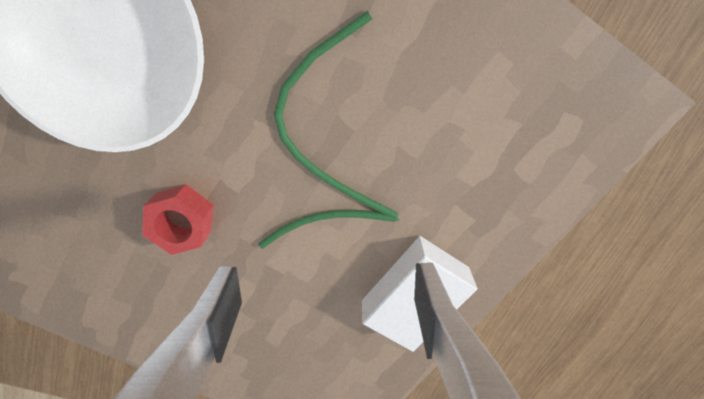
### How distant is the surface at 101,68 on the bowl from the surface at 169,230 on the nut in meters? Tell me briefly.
The distance is about 0.109 metres.

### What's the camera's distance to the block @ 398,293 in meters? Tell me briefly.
I'd say 0.292 metres.

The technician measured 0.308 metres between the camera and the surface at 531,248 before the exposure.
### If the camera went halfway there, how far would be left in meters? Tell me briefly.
That would be 0.154 metres.

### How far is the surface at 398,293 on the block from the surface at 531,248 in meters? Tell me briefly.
It comes to 0.102 metres.

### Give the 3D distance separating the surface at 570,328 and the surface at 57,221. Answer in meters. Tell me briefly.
Straight line: 0.391 metres.

